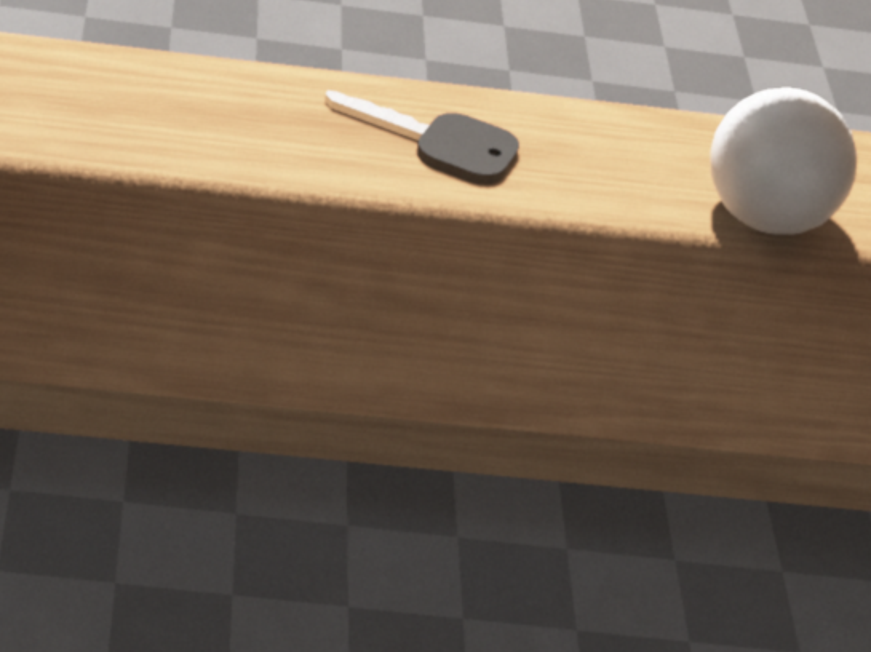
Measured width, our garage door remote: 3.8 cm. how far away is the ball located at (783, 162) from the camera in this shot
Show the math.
Real size: about 4.0 cm
Endpoints: (710, 162), (855, 162)
Apparent size = 855 - 710 = 145 px
Focal length: about 2350 px
Distance = focal length * real size / apparent size = 2350 * 4.0 / 145 = 64.8 cm
